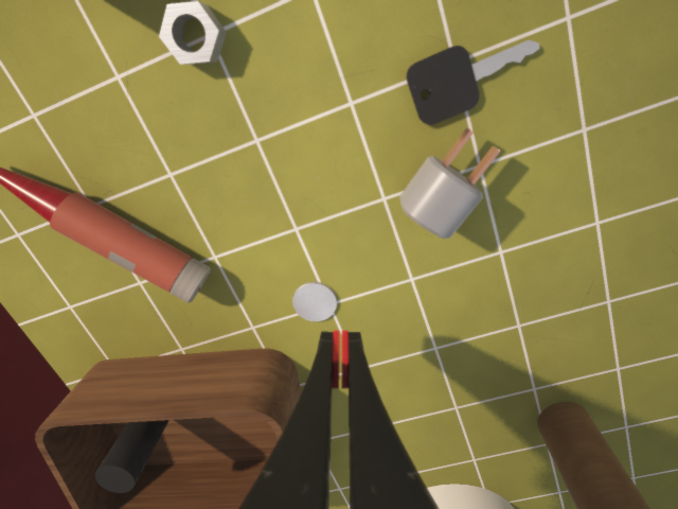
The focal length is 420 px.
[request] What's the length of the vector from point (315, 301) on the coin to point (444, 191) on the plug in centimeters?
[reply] 9 centimetres
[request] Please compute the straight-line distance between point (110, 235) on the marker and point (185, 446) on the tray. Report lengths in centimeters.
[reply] 14 centimetres
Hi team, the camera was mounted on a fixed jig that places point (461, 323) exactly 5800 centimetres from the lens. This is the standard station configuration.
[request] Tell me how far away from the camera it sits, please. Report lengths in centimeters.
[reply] Roughly 21 centimetres. The 5800 centimetres figure must have the wrong number or unit.
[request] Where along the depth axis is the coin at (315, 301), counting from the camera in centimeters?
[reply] 20 centimetres
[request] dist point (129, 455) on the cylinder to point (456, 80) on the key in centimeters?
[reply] 21 centimetres
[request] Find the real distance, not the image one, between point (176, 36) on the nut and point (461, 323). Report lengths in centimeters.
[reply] 17 centimetres
